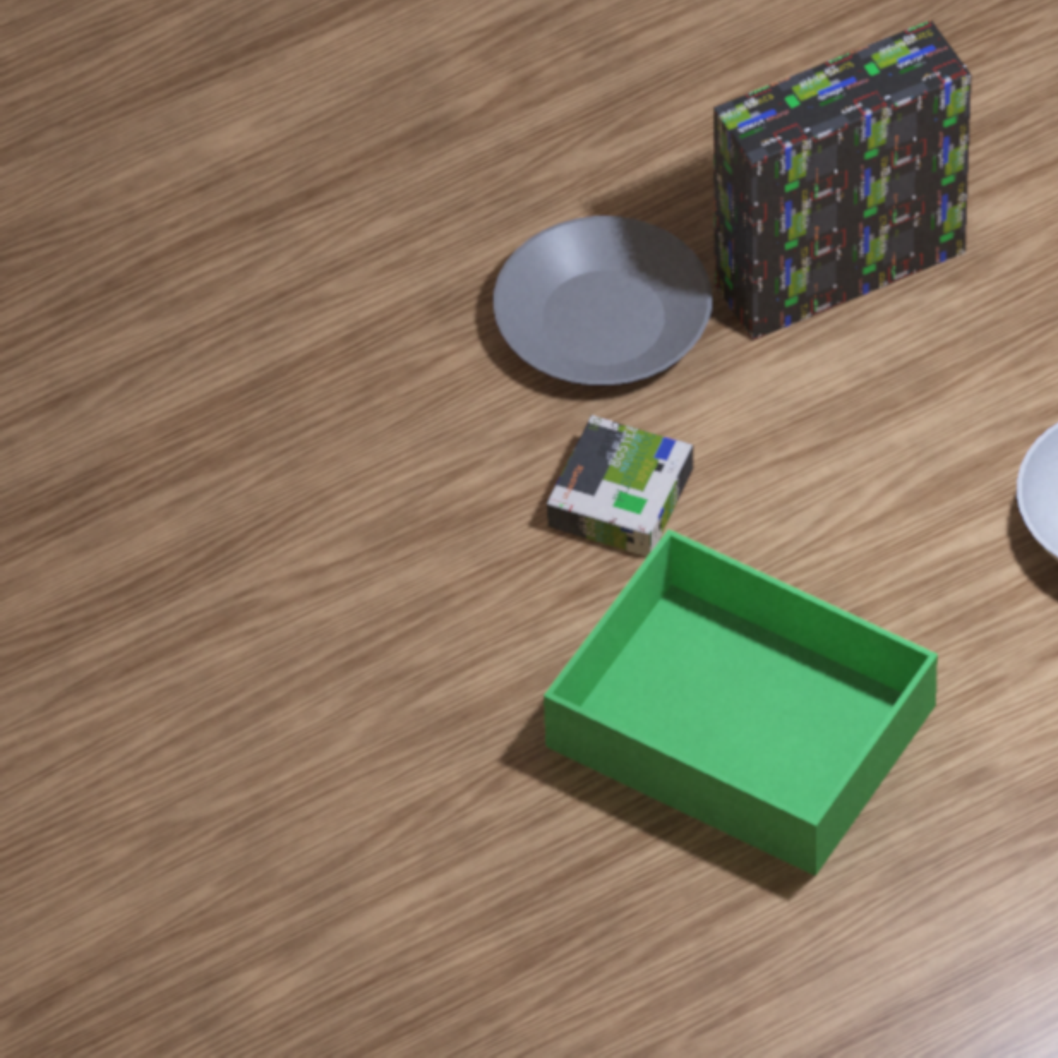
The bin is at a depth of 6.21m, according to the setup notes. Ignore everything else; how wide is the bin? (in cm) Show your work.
Depth ≈ 621.0 cm, as given
Endpoints: (594, 630), (888, 770)
Span in the image = √((888 − 594)² + (770 − 630)²) = 326 px
Focal length ≈ 6980 px
True span = depth × span in the image / focal length = 621.0 × 326 / 6980 = 29.0 cm
